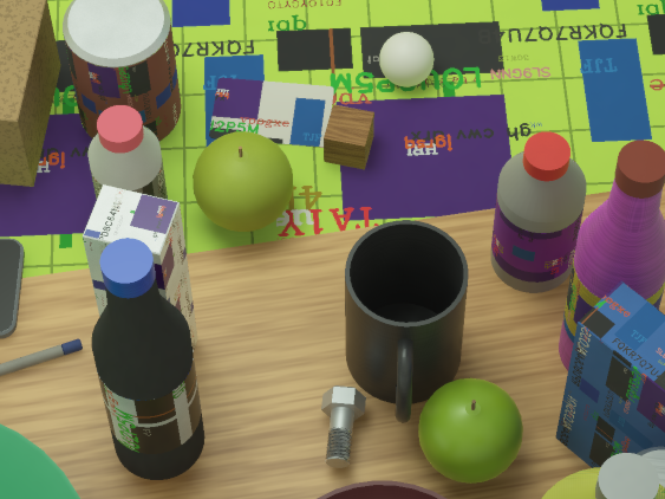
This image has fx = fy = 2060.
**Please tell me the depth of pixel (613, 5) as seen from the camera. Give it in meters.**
Relative to the camera, pixel (613, 5) sits at a depth of 1.6 m.

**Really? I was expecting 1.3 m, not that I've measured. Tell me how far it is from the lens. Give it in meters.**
The camera is separated from pixel (613, 5) by 1.6 m.

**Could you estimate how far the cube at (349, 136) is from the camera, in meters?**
Relative to the camera, the cube at (349, 136) sits at a depth of 1.5 m.

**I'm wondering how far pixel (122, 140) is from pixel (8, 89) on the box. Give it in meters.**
Straight-line distance, pixel (8, 89) on the box to pixel (122, 140): 0.1 m.

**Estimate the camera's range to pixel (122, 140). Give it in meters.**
Relative to the camera, pixel (122, 140) sits at a depth of 1.4 m.

